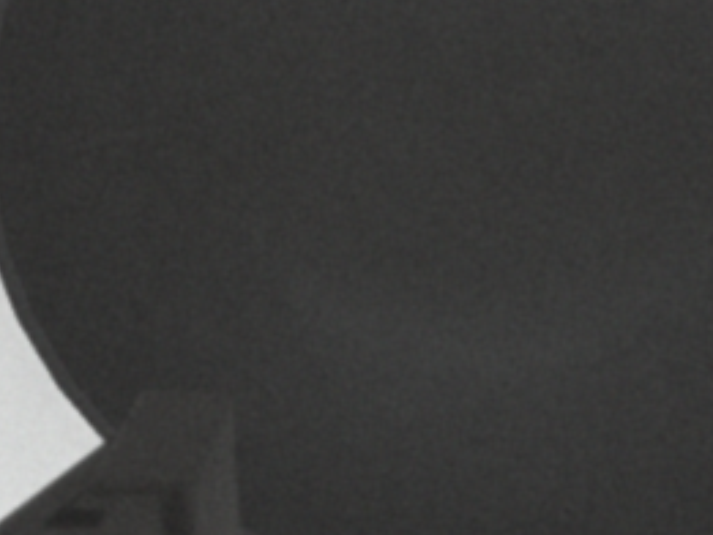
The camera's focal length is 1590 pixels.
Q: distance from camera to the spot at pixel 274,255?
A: Roughly 275 millimeters.
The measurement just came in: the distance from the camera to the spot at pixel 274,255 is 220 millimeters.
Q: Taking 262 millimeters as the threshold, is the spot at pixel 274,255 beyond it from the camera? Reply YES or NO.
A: NO.
